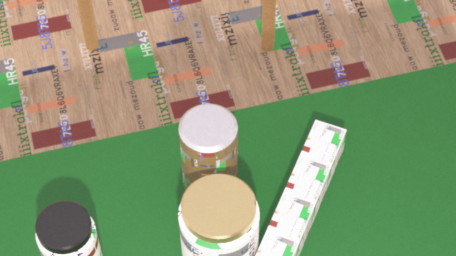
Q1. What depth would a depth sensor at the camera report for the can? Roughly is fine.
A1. 1.1 metres

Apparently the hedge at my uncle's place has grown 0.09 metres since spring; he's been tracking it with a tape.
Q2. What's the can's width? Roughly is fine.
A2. 0.06 metres

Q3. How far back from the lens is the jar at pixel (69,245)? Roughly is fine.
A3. 1.06 metres

